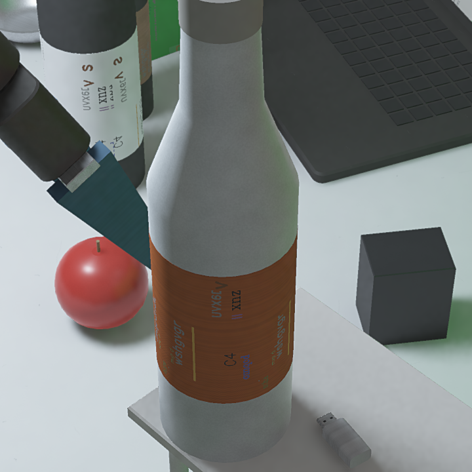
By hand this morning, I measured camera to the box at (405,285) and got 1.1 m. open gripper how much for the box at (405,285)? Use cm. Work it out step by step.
Depth = 110.0 cm (from the question)
Edge pixels: (356, 291), (454, 281)
Apparent span = √((454 - 356)² + (291 - 281)²) = 99 px
Focal length ≈ 1440 px
Physical span = depth × apparent span / focal length = 110.0 × 99 / 1440 = 7.6 cm
